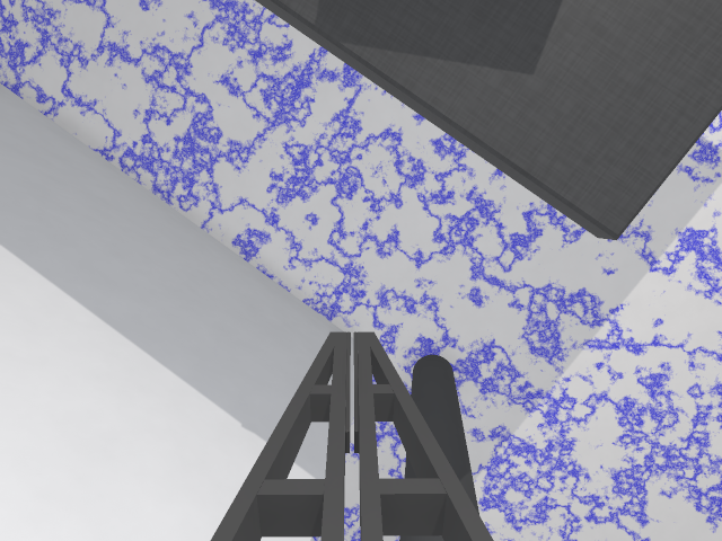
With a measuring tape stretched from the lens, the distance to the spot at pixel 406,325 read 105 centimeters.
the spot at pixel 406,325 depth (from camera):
105 centimeters.
